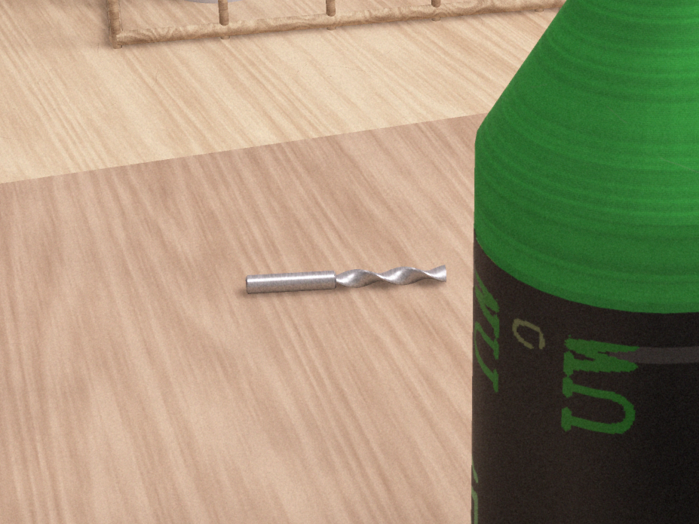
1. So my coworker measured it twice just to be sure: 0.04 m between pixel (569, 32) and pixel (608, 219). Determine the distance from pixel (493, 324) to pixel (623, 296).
Straight line: 0.04 m.
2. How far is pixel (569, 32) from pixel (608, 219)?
Straight line: 0.04 m.
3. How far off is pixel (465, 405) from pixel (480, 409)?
Straight line: 0.14 m.
